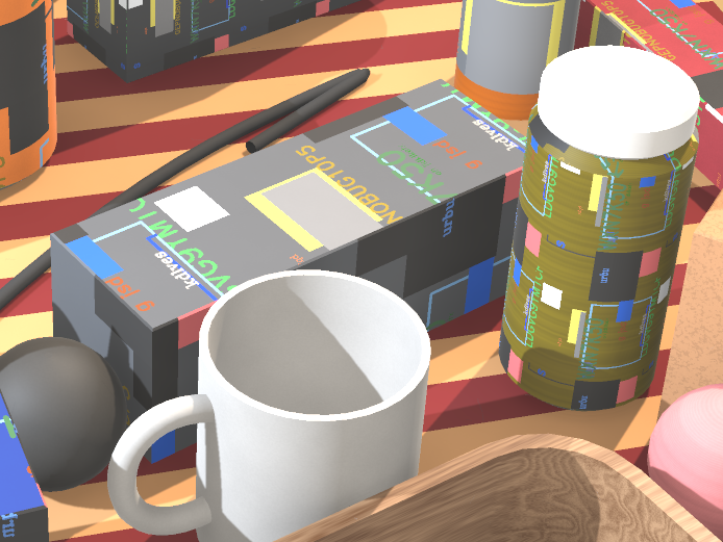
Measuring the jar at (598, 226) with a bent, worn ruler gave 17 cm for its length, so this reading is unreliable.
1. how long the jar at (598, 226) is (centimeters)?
Maybe 14.5 cm.
